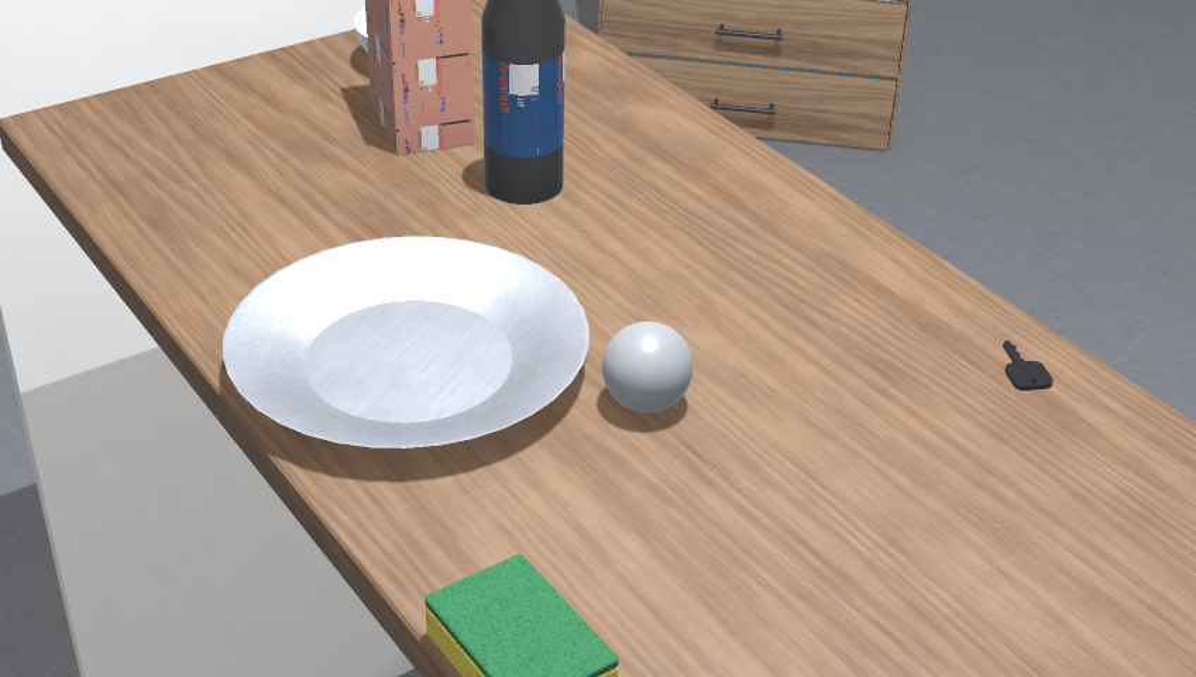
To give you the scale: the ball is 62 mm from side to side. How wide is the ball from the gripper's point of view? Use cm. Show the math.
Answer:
Real size = 6.2 cm (from the question)
There's nothing to calculate: the width is 6.2 cm.
